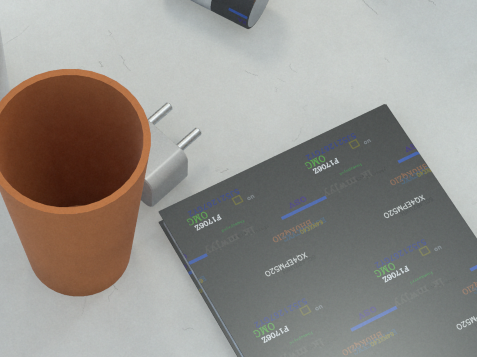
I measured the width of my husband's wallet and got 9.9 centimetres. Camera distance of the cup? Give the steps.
Actual size ≈ 6.4 cm
Opposite edges: (7, 208), (150, 149)
Size in the image = sqrt((150 - 7)^2 + (208 - 149)^2) = 155 px
Focal length ≈ 1790 px
Distance = focal length * actual size / size in the image = 1790 * 6.4 / 155 = 73.9 cm
